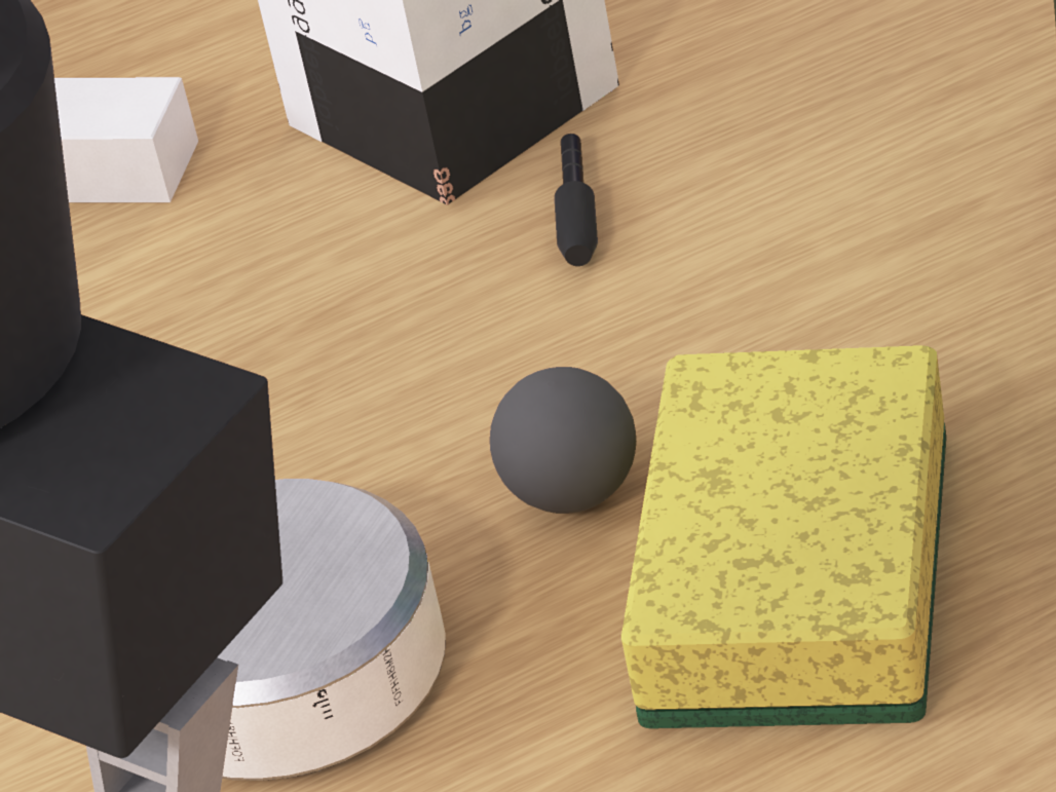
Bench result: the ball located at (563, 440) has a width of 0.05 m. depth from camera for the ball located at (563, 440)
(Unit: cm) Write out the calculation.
Real size = 5.0 cm (your figure)
Endpoints: (490, 440), (636, 440)
Size in pixels = 636 - 490 = 146 px
Focal length: about 3690 px
Distance = focal length * real size / size in pixels = 3690 * 5.0 / 146 = 126.4 cm
